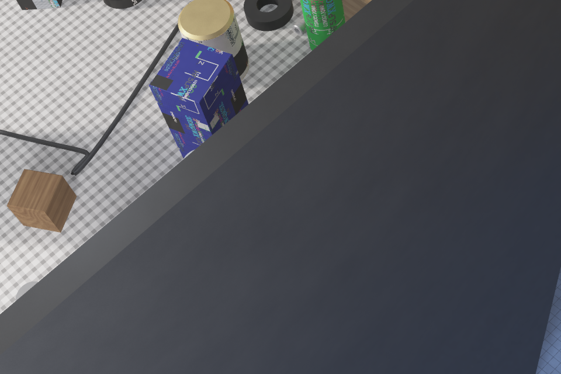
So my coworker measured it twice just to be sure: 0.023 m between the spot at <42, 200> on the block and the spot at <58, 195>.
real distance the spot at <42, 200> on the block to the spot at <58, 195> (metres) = 0.023
